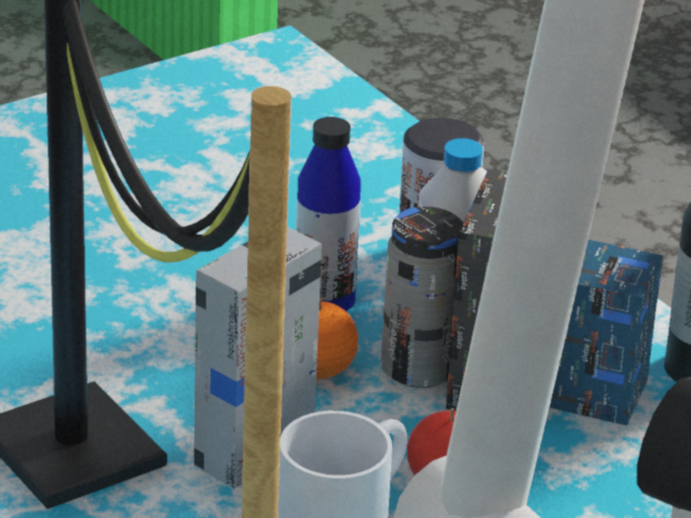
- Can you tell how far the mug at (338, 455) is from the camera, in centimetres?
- 190 centimeters.
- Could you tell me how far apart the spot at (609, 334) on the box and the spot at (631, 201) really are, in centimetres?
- 172 centimeters.
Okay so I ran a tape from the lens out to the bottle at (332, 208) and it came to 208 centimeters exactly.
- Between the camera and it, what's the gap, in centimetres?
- 208 centimeters.
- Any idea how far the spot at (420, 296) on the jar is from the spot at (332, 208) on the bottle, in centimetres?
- 12 centimeters.
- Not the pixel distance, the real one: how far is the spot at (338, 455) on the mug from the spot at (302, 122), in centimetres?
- 56 centimeters.
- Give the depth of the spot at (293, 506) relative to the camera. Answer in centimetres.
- 185 centimeters.
